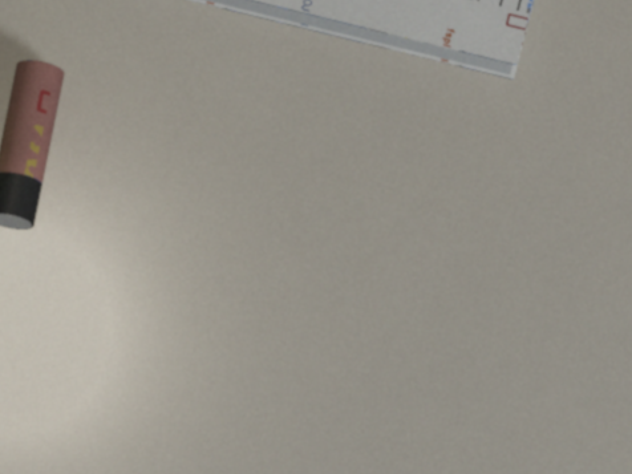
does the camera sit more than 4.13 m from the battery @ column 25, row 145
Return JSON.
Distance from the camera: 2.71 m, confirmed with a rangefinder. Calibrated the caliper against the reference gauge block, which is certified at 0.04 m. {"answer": false}
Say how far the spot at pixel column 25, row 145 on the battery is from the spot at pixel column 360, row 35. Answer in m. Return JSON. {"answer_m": 0.15}
